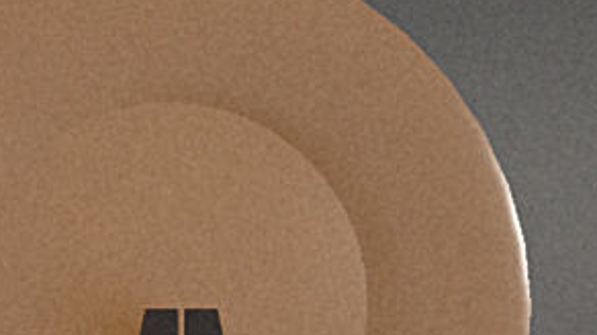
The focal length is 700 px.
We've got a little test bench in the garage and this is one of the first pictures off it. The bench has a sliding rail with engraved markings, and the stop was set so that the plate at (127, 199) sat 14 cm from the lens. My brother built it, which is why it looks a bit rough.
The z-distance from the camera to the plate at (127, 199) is 14 cm.
